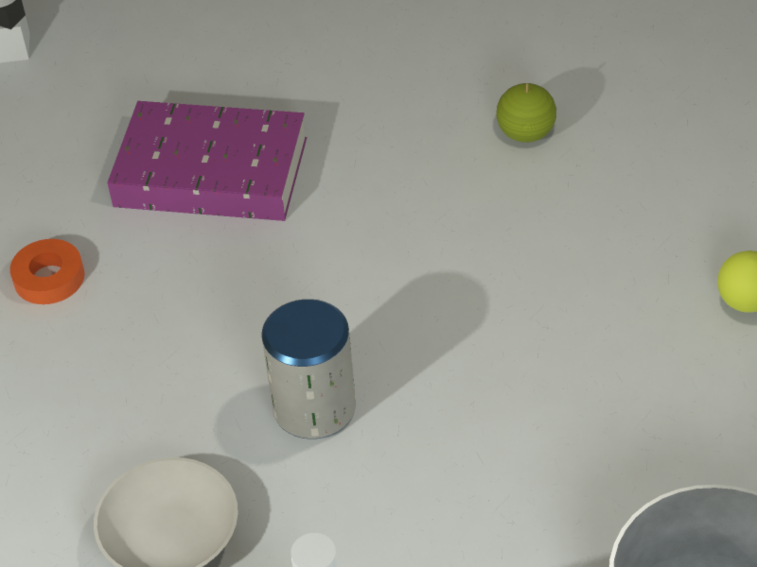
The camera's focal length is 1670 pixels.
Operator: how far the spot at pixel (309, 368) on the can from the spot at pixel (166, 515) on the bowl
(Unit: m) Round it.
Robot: ~0.2 meters
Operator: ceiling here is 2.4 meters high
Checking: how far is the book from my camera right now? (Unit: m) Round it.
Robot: ~1.7 meters
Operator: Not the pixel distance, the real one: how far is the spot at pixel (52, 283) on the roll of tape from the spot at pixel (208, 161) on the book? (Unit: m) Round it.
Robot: ~0.2 meters
